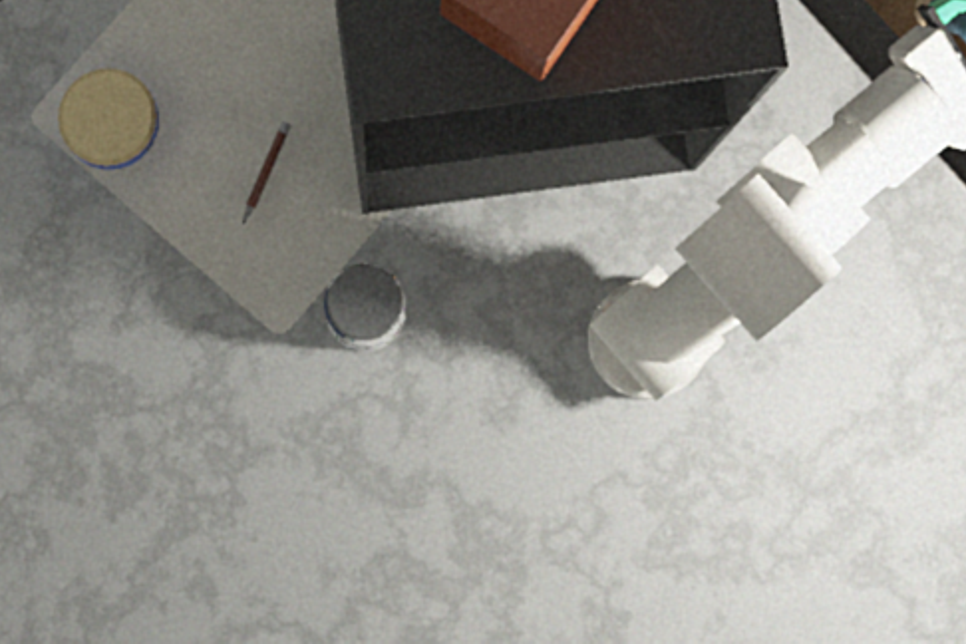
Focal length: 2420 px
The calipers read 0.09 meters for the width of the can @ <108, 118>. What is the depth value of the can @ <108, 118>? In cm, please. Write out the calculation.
Actual size = 9.0 cm (from the question)
Edges: (73, 83), (143, 153)
Size in pixels = sqrt((143 - 73)**2 + (153 - 83)**2) = 99 px
Depth = focal length * actual size / size in pixels = 2420 * 9.0 / 99 = 220.0 cm
